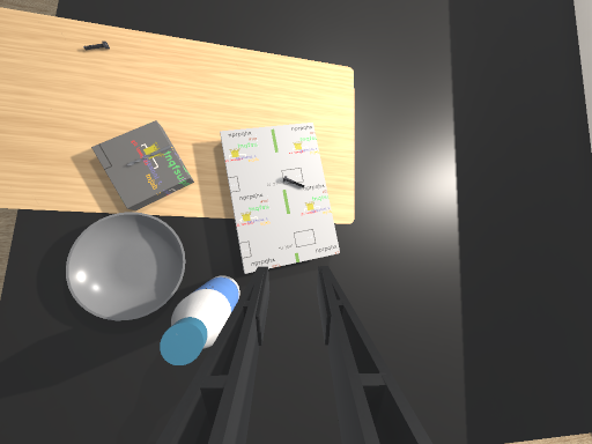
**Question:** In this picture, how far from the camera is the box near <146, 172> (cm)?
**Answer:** about 29.7 cm

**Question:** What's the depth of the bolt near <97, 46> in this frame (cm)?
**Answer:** about 31.9 cm

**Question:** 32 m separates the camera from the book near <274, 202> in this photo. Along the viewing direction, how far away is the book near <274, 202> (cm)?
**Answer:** It looks closer to 31.6 cm, so I'd double-check that 32 m.

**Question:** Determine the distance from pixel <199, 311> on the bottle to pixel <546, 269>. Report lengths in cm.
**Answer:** about 62.5 cm

